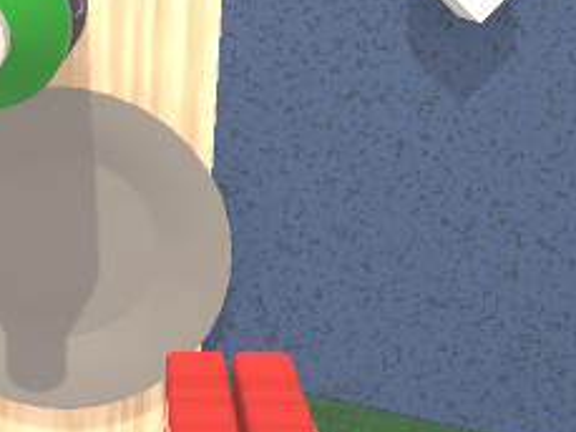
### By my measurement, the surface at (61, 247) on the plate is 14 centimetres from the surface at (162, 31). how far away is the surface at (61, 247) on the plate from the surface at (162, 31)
14 centimetres.

